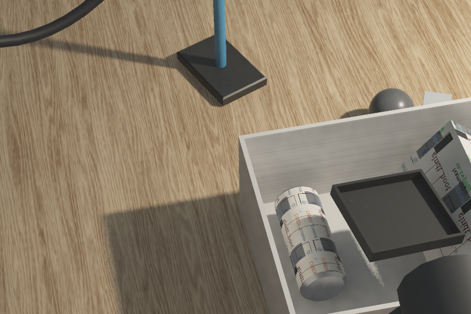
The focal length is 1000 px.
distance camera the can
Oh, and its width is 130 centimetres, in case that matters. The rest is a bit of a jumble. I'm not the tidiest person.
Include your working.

130 centimetres can't be right, so I'll go by the picture.
Real size ≈ 5.2 cm
Opposite edges: (287, 250), (332, 236)
Size in the image = √((332 - 287)² + (250 - 236)²) = 47 px
Distance = focal length · real size / size in the image = 1000 · 5.2 / 47 = 110.6 cm
